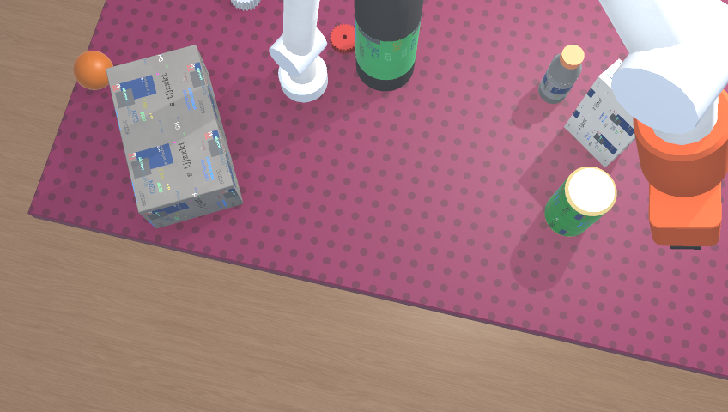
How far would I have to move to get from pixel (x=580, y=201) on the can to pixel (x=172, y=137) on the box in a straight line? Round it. Looks like 54 cm.
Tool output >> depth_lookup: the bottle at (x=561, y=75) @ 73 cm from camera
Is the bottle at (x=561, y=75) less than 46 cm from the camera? no
